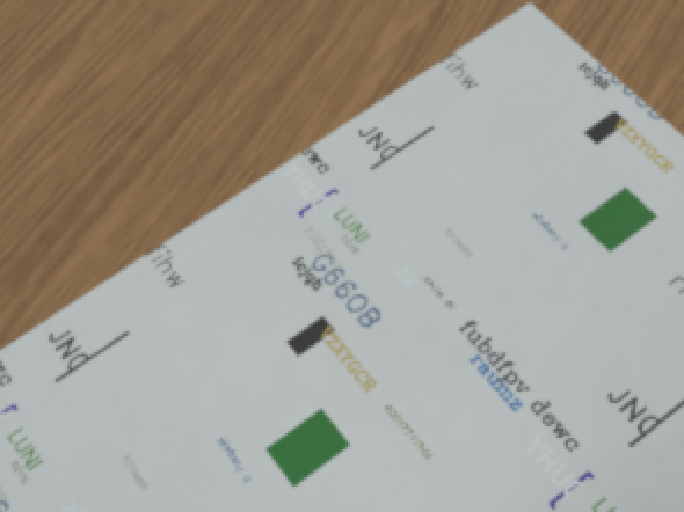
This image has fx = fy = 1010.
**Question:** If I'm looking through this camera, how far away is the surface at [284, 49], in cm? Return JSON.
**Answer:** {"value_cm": 37.8}

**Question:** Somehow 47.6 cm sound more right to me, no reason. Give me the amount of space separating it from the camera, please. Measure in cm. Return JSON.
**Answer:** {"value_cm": 37.8}

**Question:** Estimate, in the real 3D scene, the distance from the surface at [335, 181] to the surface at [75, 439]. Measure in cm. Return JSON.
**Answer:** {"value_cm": 12.1}

